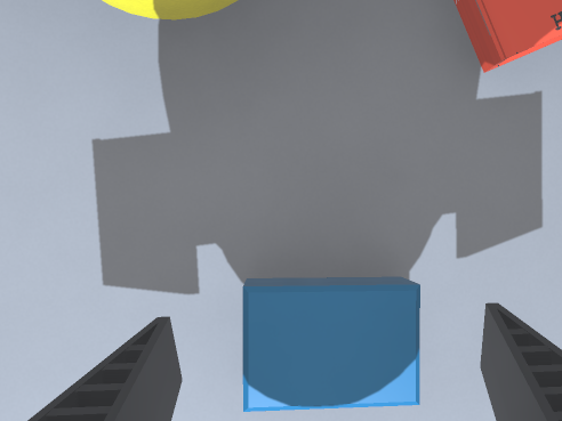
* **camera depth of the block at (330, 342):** 5.2 in.
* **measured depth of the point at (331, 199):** 6.1 in.
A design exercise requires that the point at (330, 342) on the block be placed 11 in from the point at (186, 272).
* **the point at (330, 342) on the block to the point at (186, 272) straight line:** 1.7 in.
